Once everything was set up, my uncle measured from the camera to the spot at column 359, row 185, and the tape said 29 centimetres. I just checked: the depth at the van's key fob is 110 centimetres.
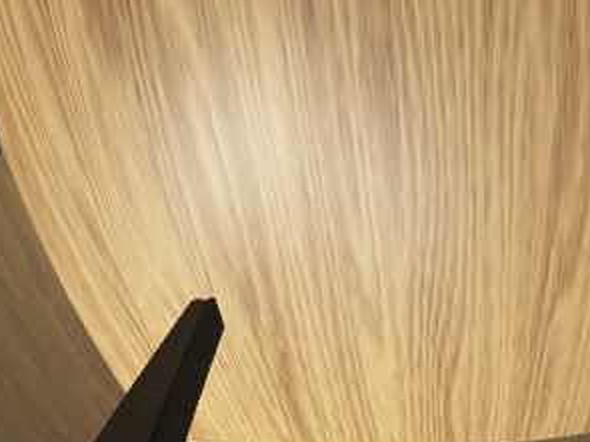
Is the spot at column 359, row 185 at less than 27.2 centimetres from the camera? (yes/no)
No

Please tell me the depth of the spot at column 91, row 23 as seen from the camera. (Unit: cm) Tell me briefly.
26.4 centimetres.

